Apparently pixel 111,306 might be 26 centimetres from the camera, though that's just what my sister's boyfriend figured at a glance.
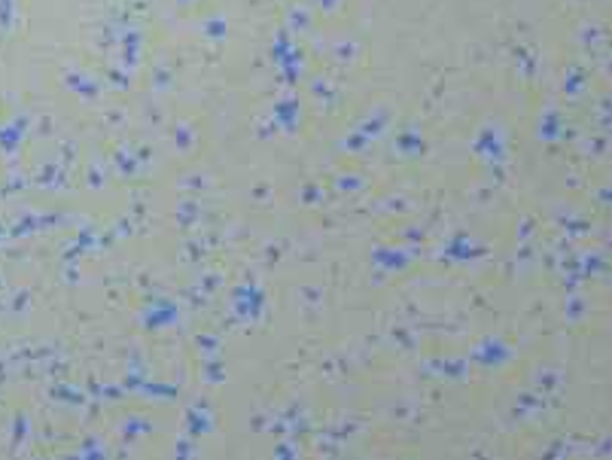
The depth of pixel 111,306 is 20.4 centimetres.
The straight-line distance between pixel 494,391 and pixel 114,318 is 5.4 centimetres.
